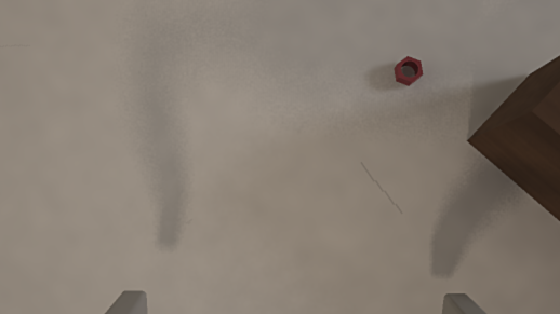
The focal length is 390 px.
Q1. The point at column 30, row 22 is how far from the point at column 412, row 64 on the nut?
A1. That's roughly 168 millimetres.

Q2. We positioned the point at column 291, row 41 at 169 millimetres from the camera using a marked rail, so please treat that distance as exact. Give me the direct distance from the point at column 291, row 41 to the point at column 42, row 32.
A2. I get 111 millimetres.

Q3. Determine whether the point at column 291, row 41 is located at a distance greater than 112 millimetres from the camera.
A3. Yes

